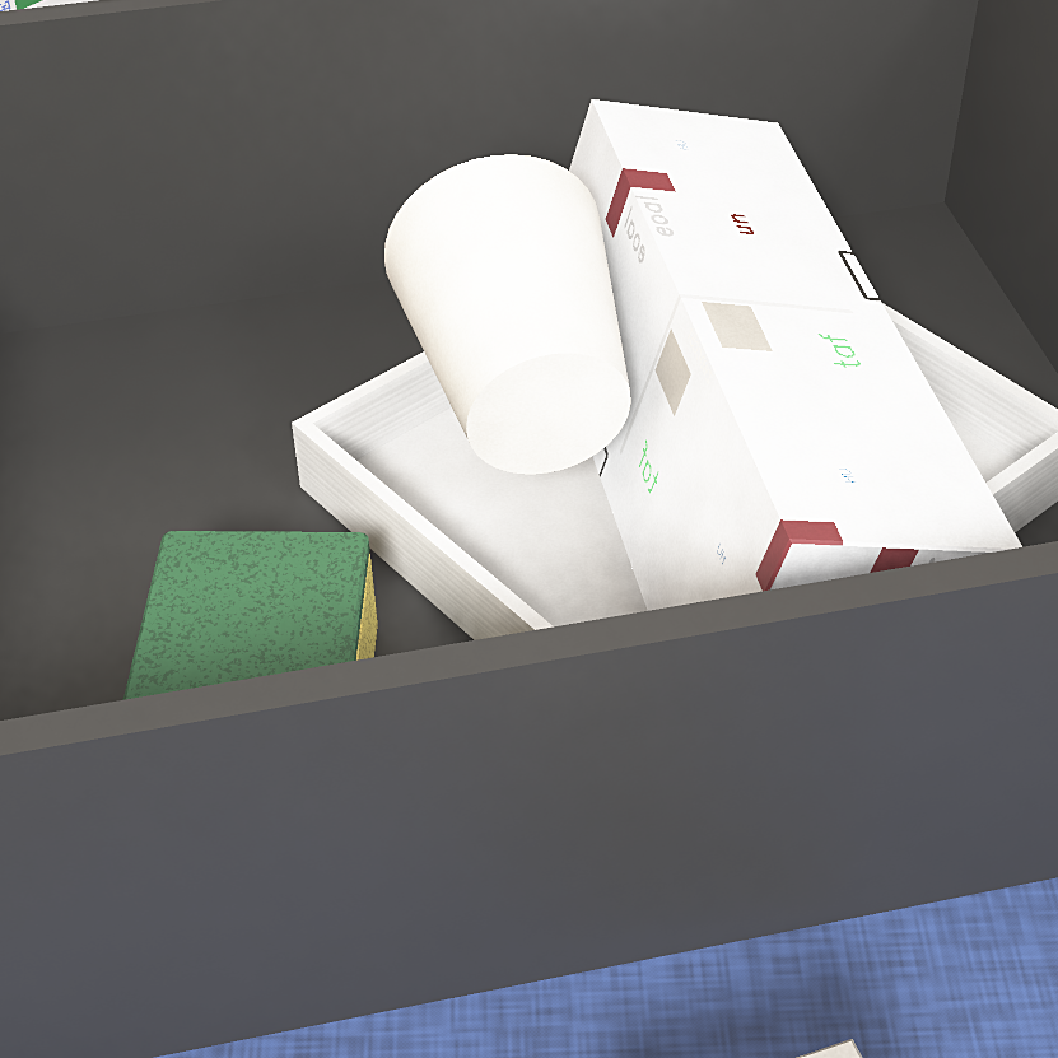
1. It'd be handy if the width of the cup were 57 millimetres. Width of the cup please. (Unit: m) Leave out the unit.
0.058
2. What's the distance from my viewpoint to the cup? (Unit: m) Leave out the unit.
0.509
